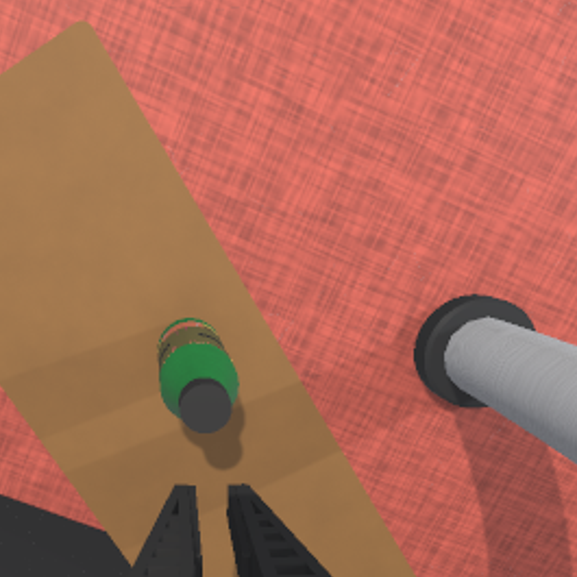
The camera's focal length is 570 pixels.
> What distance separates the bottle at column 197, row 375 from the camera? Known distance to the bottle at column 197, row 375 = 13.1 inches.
According to the information above, 13.1 inches.
